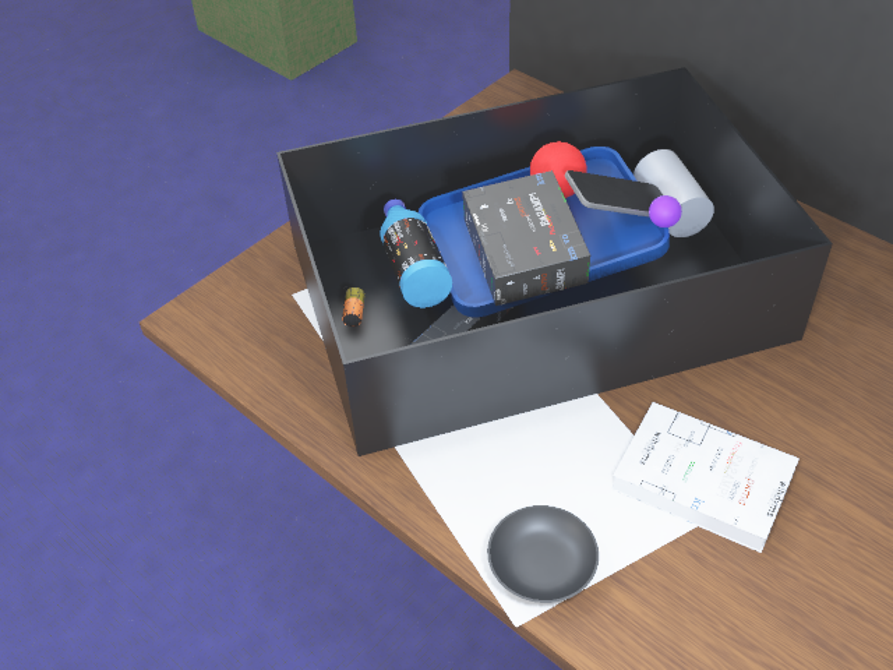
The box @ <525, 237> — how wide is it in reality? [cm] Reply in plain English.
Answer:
roughly 12.9 cm
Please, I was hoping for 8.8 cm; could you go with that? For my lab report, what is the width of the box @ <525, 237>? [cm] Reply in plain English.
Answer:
Around 12.9 cm, I'd say.
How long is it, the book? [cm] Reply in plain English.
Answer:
Approximately 17.8 cm.
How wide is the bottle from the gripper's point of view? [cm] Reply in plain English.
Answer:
My estimate is 6.5 cm.
